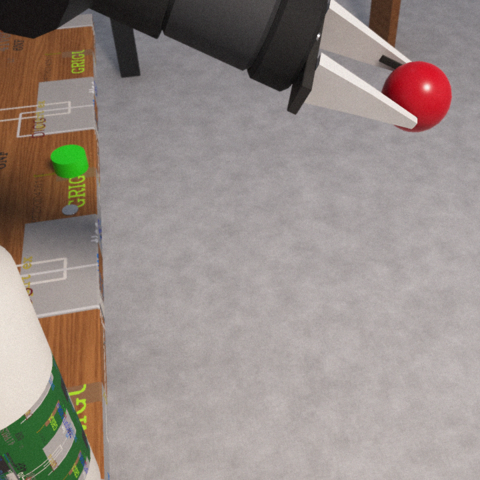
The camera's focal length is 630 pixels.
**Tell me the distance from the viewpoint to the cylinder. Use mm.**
772

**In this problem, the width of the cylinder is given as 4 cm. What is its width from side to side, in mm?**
40

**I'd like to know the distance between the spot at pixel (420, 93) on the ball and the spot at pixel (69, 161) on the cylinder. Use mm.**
525

